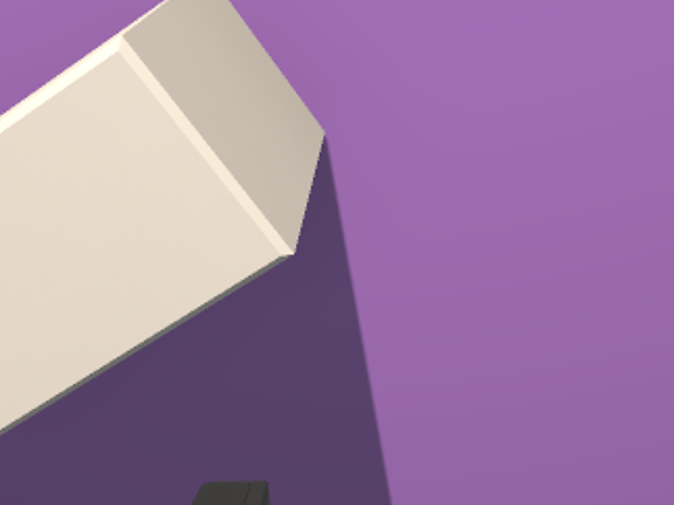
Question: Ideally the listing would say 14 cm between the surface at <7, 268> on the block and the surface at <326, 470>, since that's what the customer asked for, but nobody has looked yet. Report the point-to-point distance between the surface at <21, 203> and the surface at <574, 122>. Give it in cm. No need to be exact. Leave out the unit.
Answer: 12

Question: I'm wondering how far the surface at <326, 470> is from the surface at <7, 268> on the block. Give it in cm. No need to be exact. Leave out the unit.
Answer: 13

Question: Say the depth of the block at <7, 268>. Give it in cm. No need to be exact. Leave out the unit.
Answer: 16

